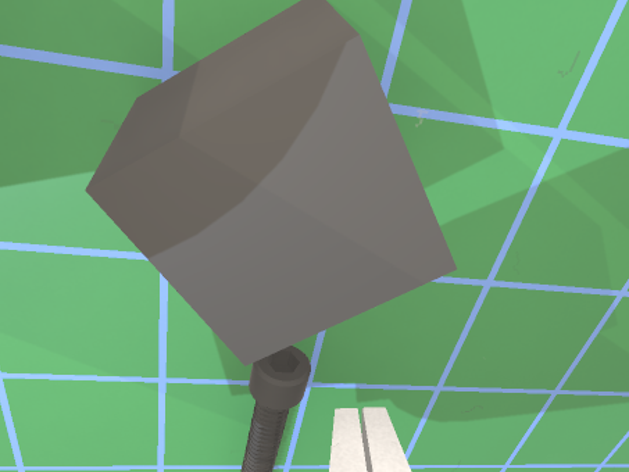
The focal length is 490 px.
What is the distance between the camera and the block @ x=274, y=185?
about 5.3 centimeters

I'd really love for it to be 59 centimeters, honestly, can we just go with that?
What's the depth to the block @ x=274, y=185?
about 5.3 centimeters

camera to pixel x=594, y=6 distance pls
about 7.8 centimeters

